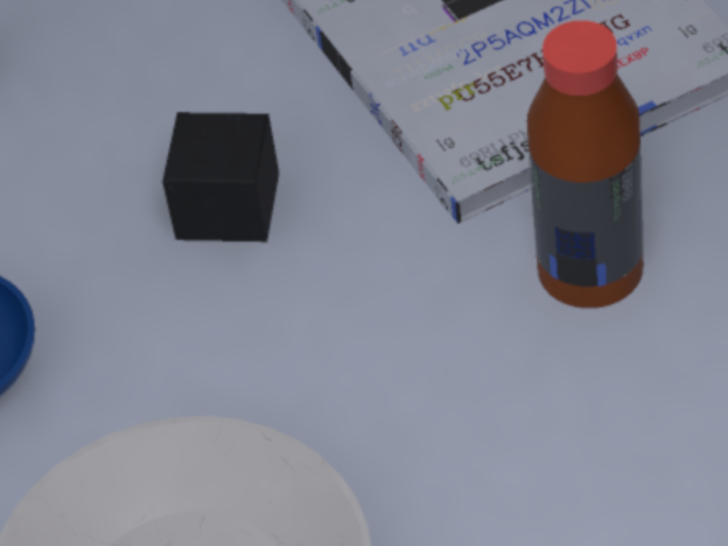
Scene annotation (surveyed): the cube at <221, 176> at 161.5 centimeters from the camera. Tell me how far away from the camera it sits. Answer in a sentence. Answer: Along the camera's viewing axis, the cube at <221, 176> is 161.5 centimeters out.
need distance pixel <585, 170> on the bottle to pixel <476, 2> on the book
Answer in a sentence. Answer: From pixel <585, 170> on the bottle to pixel <476, 2> on the book it is 27.6 centimeters.
